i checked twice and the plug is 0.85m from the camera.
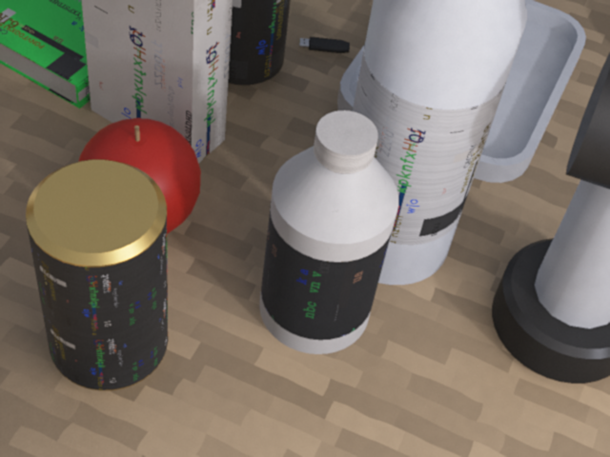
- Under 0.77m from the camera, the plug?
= No.
